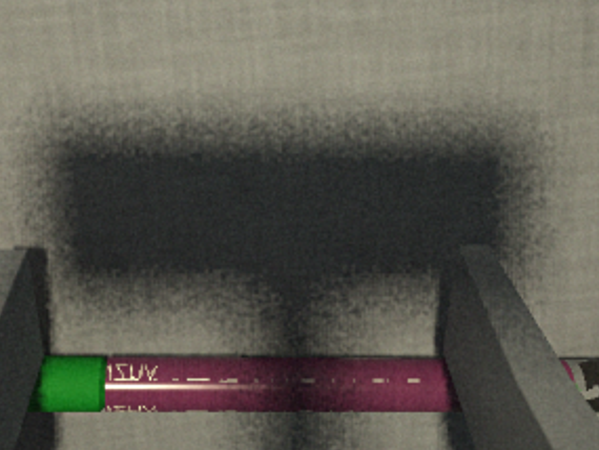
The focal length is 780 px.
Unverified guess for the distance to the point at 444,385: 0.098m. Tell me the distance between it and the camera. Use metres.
0.137
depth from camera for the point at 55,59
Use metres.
0.116
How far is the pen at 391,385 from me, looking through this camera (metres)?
0.136
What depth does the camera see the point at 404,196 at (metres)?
0.132
